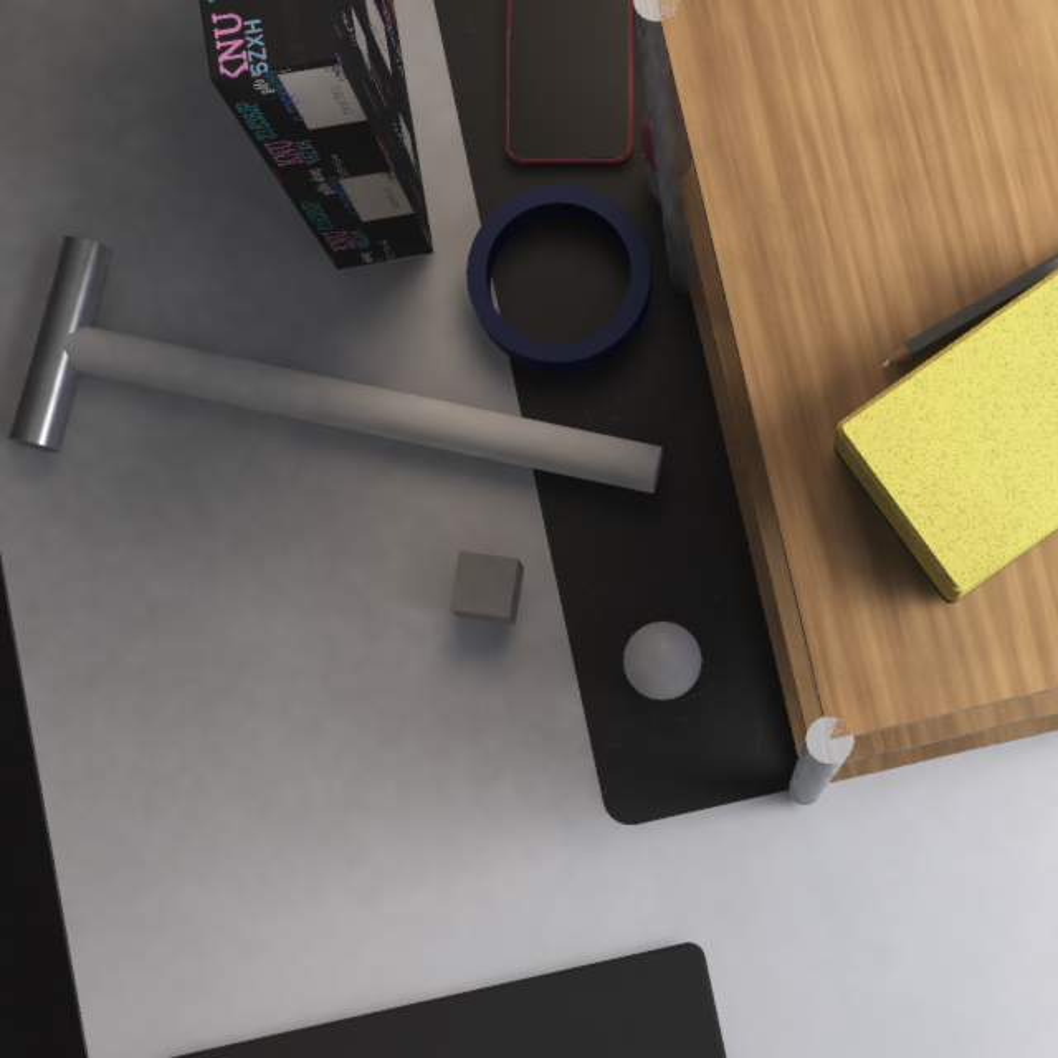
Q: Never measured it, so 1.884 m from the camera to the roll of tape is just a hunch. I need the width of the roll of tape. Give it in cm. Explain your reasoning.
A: Depth: about 117.8 cm
Endpoints: (480, 318), (641, 237)
Apparent span = sqrt((641 - 480)^2 + (318 - 237)^2) = 180 px
Focal length: about 2260 px
Actual span = depth * apparent span / focal length = 117.8 * 180 / 2260 = 9.4 cm
